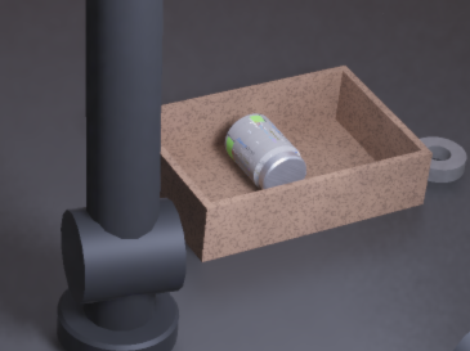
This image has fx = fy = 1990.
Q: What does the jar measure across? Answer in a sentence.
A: That'd be about 0.06m.
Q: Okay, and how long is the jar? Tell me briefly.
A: Looks like 0.1m.
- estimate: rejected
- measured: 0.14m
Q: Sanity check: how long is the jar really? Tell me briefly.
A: 0.14m.
